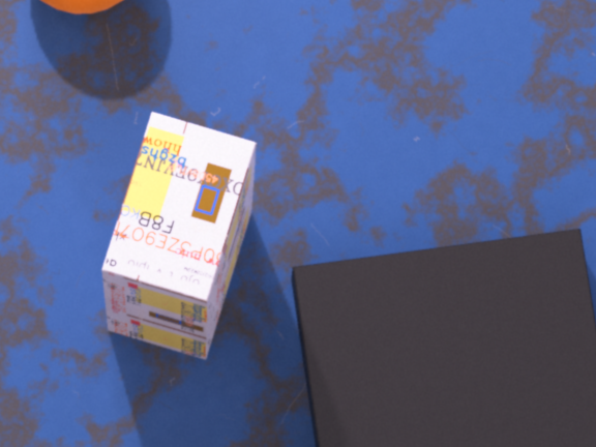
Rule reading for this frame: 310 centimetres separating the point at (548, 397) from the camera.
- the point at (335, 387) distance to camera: 310 centimetres
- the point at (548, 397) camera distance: 310 centimetres
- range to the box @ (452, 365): 310 centimetres
